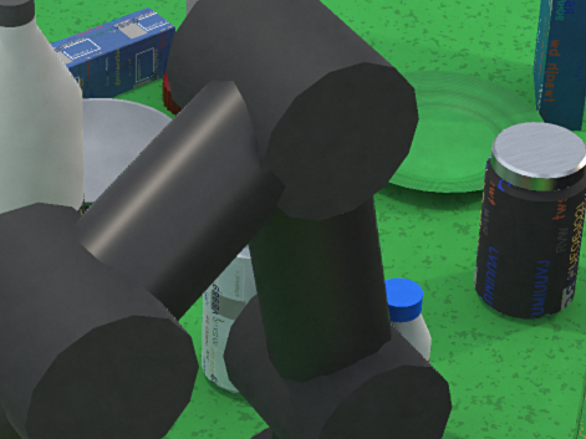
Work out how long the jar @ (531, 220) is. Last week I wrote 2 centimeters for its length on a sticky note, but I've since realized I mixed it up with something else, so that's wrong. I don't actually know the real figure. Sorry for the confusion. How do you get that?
Distance ≈ 174.6 cm
Edge pixels: (521, 318), (543, 124)
Size in pixels = √((543 - 521)² + (318 - 124)²) = 195 px
Focal length ≈ 2450 px
True size = distance × size in pixels / focal length = 174.6 × 195 / 2450 = 13.9 cm
